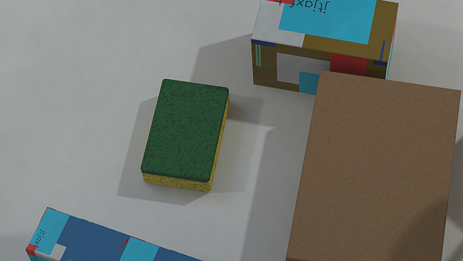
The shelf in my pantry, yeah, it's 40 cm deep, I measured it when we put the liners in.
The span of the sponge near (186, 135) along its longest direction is 10 cm.
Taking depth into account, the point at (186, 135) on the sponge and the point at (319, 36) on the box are 15 cm apart.
